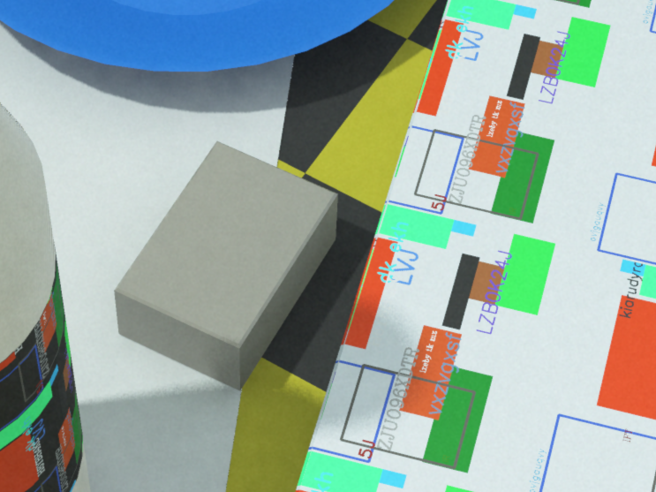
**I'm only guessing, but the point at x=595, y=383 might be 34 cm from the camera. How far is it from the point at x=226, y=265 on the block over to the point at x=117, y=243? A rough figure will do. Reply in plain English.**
From the point at x=226, y=265 on the block to the point at x=117, y=243 it is 4 cm.

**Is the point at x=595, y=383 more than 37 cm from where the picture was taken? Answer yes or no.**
Yes.

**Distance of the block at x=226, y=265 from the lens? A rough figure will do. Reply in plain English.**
Relative to the camera, the block at x=226, y=265 sits at a depth of 53 cm.

